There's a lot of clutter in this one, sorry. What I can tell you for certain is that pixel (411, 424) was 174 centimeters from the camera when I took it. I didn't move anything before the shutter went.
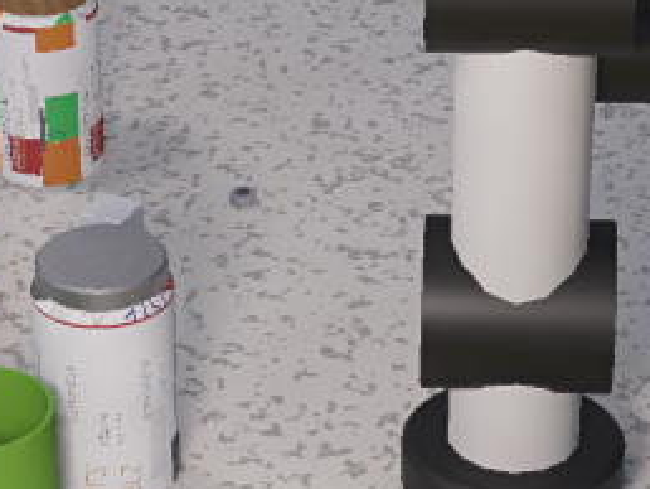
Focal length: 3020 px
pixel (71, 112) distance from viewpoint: 201 centimeters
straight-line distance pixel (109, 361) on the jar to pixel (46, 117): 38 centimeters
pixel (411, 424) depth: 174 centimeters
